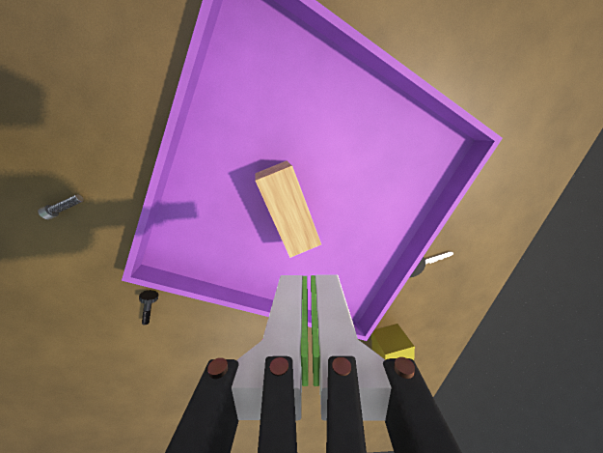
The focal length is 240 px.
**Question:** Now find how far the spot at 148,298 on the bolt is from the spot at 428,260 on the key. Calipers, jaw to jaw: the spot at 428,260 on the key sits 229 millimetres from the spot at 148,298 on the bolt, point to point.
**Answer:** 229 millimetres.

